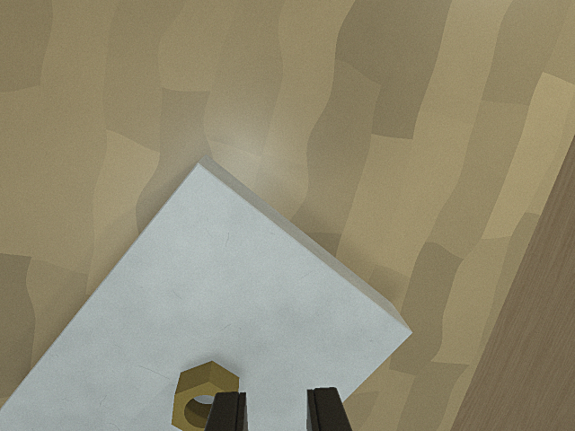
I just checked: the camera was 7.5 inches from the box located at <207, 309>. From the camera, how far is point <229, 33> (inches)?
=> 7.4
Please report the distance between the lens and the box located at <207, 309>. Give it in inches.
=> 7.5
